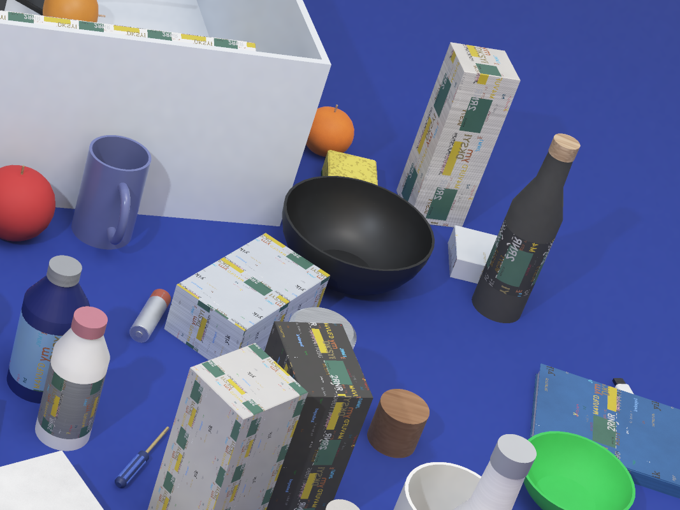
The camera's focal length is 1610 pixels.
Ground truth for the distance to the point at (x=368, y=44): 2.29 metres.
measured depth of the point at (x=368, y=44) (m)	2.29
